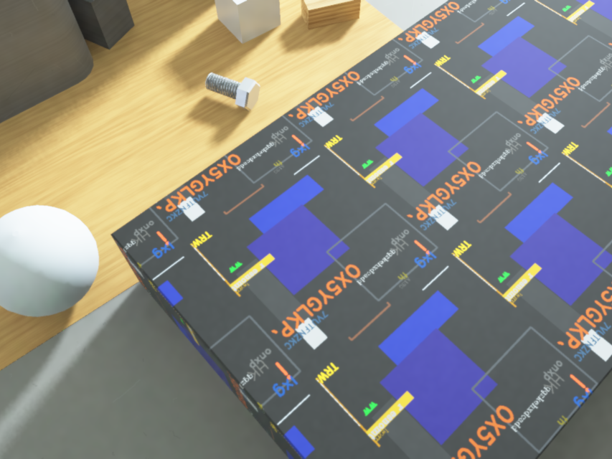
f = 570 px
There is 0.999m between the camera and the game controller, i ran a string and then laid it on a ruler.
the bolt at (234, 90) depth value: 0.377m
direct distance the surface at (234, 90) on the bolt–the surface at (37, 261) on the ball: 0.17m
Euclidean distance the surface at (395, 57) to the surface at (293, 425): 0.213m
